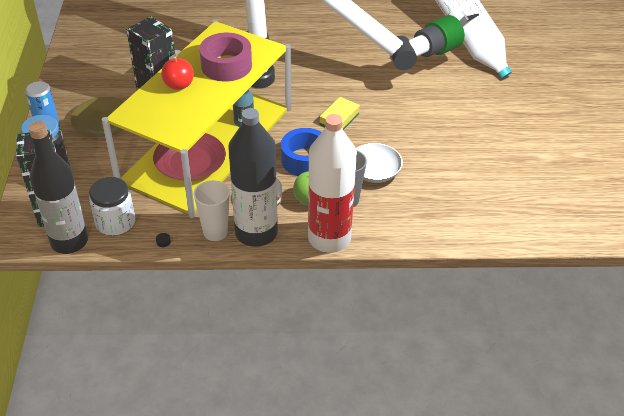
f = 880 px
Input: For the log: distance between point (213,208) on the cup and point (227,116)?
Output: About 0.4m.
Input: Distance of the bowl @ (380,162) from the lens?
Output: About 1.94m.
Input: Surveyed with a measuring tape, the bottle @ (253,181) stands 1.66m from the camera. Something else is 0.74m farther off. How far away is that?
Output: 2.4m.
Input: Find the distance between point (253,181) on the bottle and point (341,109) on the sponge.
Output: About 0.47m.
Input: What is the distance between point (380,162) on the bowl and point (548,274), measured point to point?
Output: About 0.85m.
